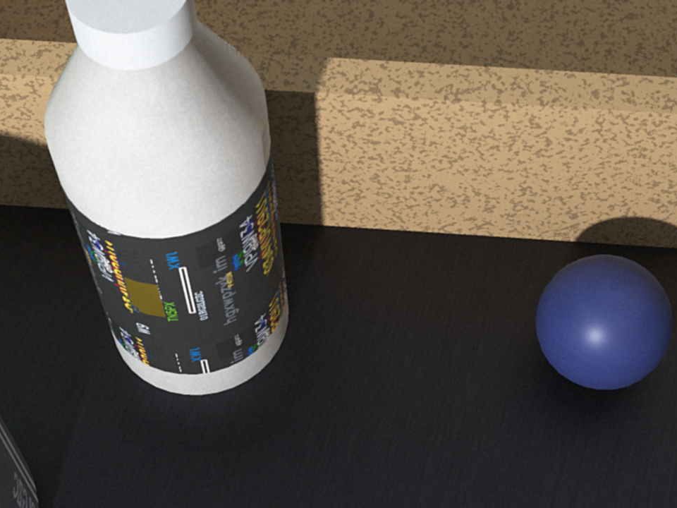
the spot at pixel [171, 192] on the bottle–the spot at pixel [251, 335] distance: 9 centimetres
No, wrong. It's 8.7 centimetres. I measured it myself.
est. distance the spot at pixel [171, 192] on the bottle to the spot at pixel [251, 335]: 8.7 centimetres
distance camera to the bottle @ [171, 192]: 33.8 centimetres
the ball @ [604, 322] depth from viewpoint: 39.9 centimetres
